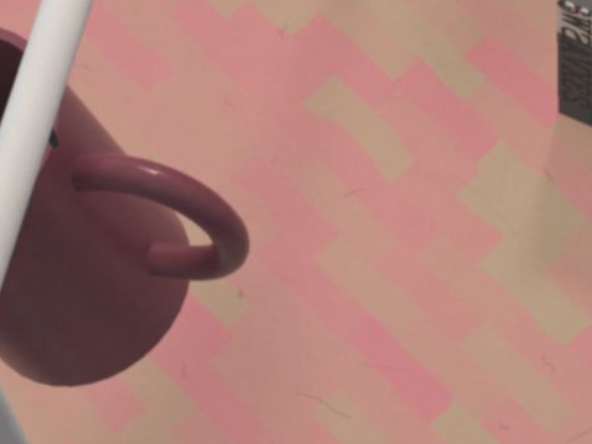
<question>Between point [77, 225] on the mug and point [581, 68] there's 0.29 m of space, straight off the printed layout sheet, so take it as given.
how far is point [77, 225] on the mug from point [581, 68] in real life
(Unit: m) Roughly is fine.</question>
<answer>0.29 m</answer>
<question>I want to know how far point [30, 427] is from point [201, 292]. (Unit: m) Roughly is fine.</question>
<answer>0.07 m</answer>
